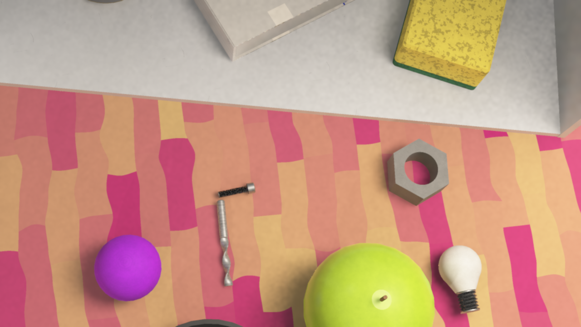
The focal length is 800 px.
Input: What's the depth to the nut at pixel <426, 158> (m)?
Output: ~0.578 m
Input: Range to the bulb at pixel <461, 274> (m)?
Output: ~0.54 m
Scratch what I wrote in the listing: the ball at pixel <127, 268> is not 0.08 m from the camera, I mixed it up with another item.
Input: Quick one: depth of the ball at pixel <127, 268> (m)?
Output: ~0.501 m
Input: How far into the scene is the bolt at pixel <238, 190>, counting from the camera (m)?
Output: ~0.562 m
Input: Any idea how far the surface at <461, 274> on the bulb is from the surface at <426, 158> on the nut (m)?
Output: ~0.089 m
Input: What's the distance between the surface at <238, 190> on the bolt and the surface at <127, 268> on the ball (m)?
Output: ~0.101 m
